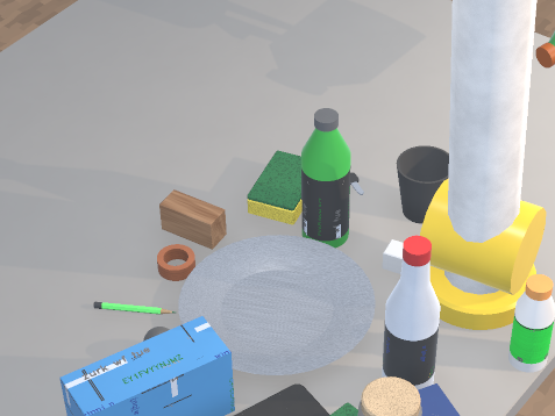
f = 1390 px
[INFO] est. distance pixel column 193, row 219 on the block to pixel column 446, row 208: 0.34 m
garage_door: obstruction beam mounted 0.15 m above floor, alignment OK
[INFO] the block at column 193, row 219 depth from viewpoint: 1.79 m
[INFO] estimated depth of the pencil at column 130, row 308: 1.72 m
